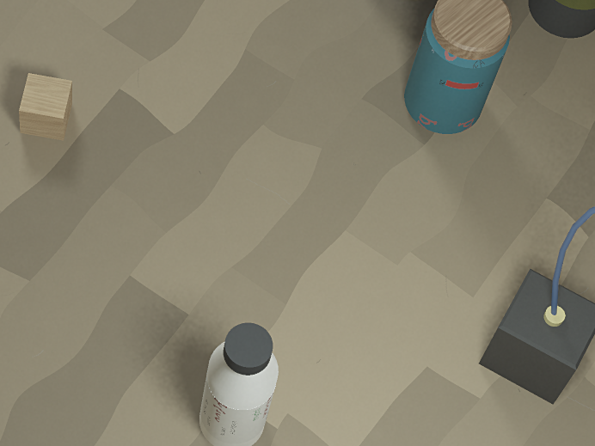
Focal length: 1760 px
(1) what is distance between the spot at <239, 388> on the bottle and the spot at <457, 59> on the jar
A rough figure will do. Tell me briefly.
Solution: 0.29 m or so.
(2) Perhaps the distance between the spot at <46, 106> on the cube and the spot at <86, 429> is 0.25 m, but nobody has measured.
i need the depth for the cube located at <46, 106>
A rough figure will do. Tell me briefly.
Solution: Roughly 1.26 m.
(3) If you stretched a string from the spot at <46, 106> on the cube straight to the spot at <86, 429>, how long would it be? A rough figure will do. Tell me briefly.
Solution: 0.24 m
